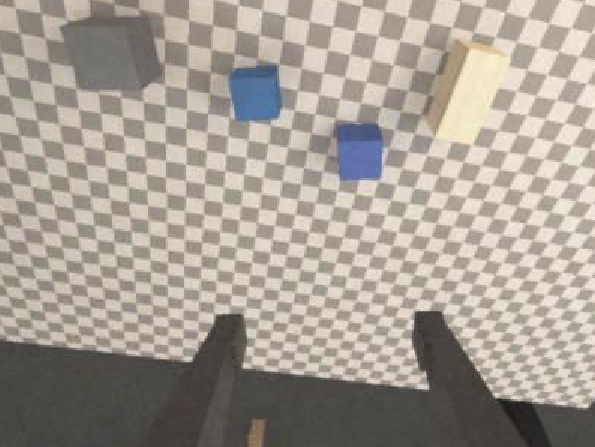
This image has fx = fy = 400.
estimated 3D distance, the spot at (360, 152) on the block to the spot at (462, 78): 11.2 cm
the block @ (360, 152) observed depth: 38 cm
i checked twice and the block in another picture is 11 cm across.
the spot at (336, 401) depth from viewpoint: 219 cm
